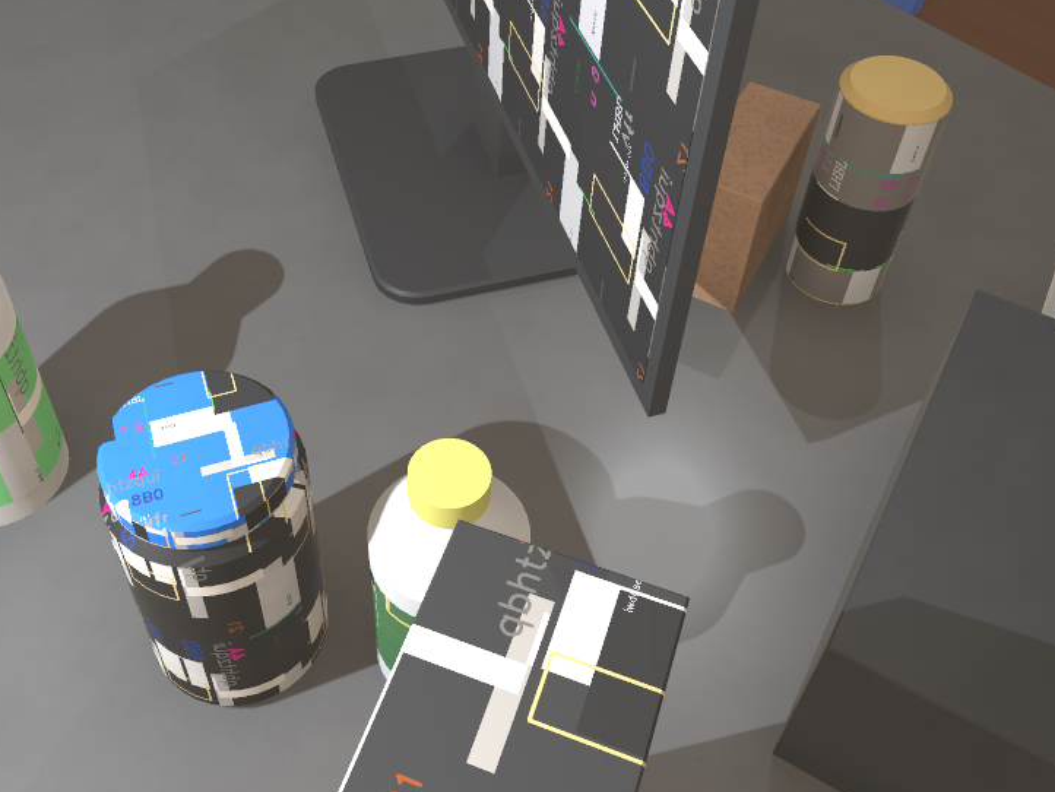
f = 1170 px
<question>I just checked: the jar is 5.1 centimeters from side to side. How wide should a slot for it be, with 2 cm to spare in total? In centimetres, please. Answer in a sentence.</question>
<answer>It works out to 7.1 cm.</answer>
